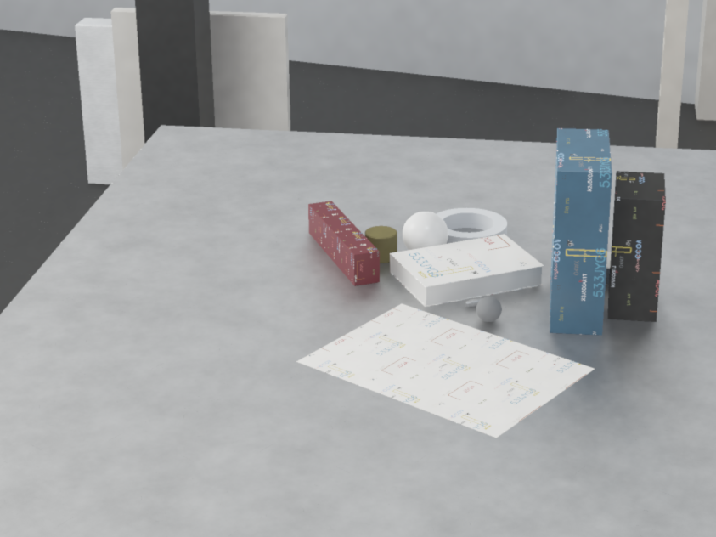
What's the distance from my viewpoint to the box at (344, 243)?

approximately 6.9 feet

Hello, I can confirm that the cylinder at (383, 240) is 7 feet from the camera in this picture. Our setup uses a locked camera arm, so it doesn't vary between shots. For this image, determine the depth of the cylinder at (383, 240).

7 feet

